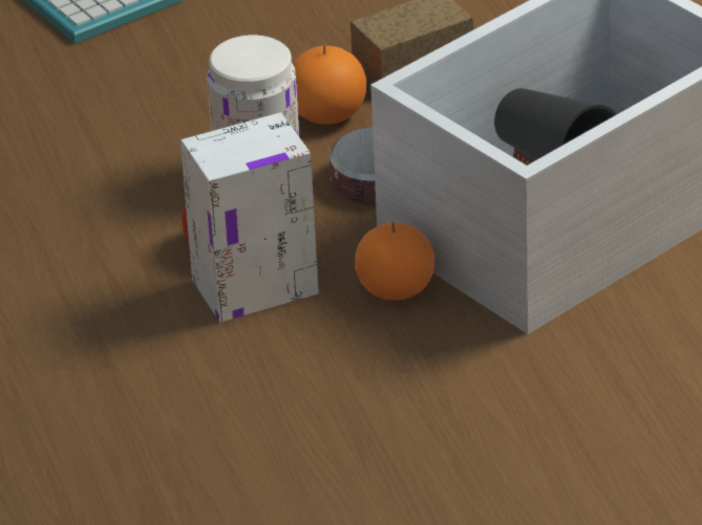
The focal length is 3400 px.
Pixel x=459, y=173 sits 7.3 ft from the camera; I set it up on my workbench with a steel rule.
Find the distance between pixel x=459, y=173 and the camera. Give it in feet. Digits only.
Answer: 7.3
